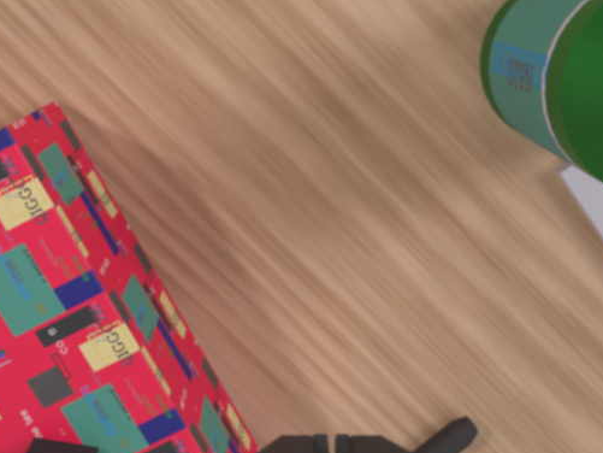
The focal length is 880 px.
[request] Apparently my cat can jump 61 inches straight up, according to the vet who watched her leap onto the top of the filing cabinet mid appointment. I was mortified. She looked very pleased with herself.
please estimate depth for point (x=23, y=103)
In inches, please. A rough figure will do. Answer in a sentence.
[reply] It's about 13 inches away.
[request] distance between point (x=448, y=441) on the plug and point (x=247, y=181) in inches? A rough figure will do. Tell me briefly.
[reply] Close to 5 inches.
